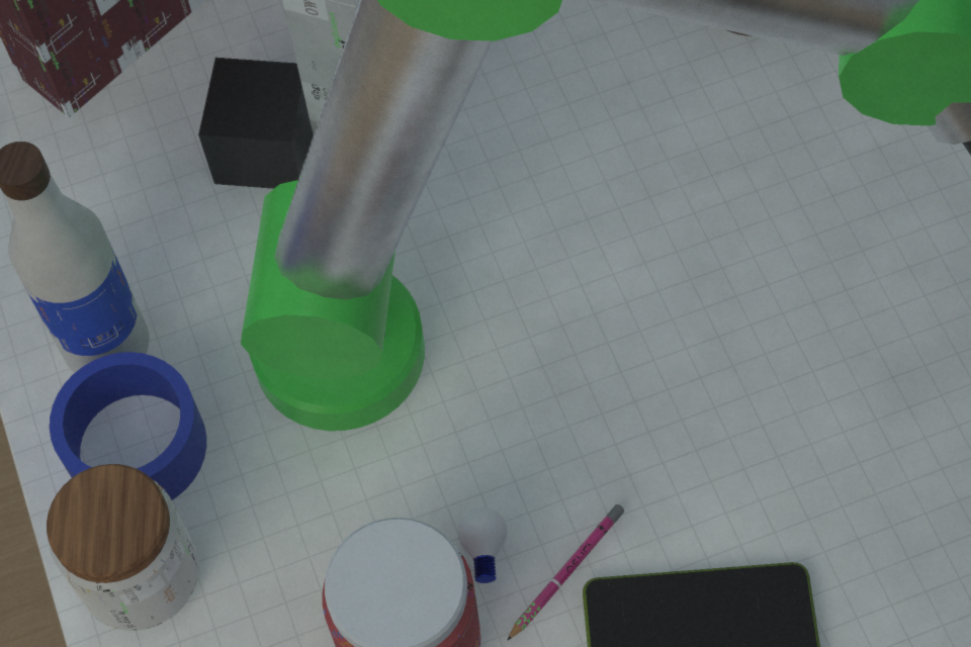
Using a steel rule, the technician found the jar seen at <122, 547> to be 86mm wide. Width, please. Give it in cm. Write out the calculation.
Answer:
True size ≈ 8.6 cm (from the question)
No estimate is needed, so the answer is 8.6 cm.
